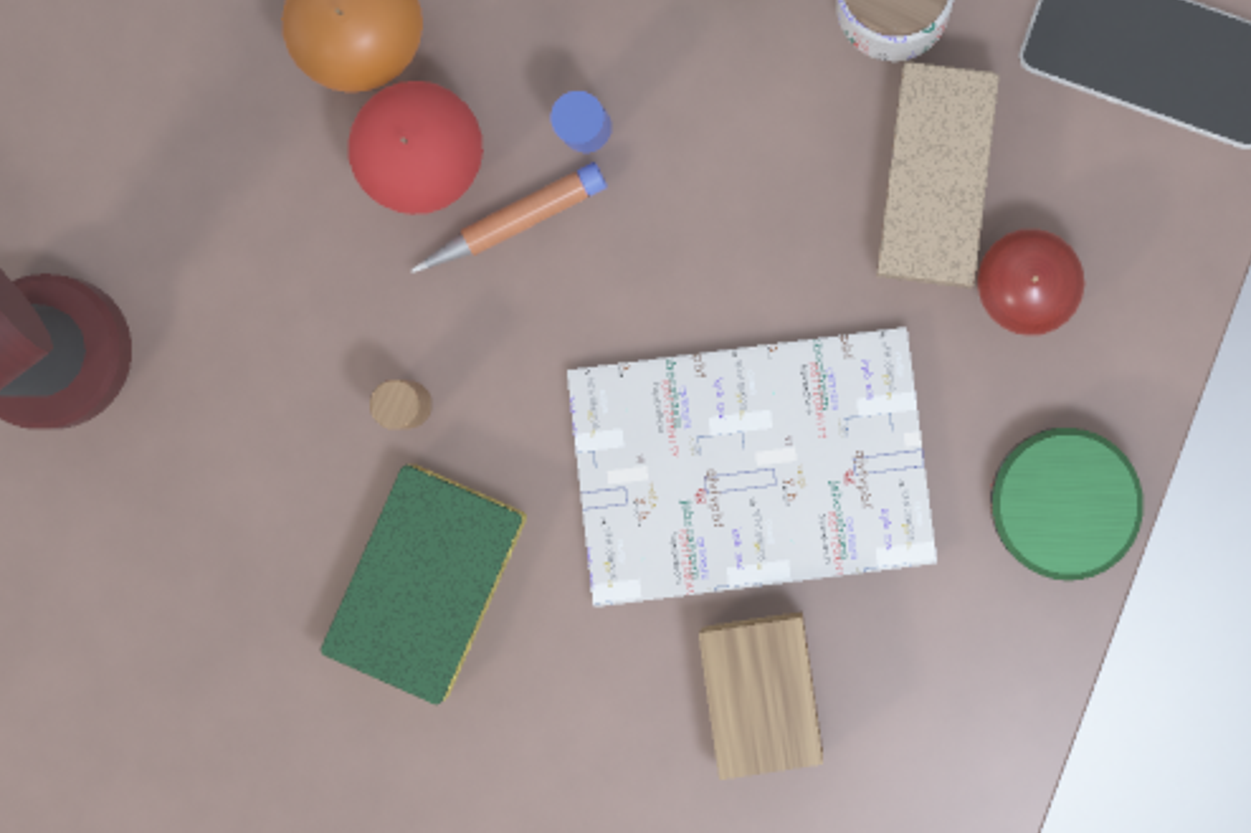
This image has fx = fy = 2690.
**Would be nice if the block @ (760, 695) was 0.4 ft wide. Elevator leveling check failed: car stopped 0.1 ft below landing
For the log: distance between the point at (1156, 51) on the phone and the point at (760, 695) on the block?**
Approx. 1.4 ft

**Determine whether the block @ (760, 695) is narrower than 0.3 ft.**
Yes

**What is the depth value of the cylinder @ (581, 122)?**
Approx. 5 ft

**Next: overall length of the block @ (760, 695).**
Approx. 0.3 ft

